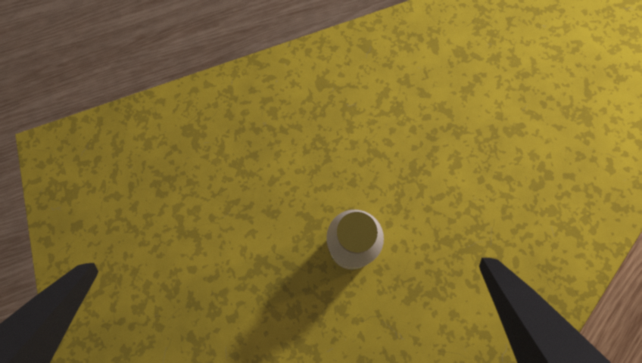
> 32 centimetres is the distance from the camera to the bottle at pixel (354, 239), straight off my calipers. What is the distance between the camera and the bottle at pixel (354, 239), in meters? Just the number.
0.32
